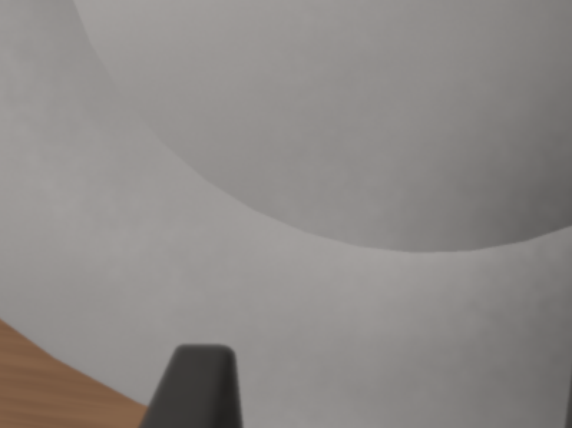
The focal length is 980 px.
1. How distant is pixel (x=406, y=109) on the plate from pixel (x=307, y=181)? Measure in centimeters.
approximately 2.9 cm
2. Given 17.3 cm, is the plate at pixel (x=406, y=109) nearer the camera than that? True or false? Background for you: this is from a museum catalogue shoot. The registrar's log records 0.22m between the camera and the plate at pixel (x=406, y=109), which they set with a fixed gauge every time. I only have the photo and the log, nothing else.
false
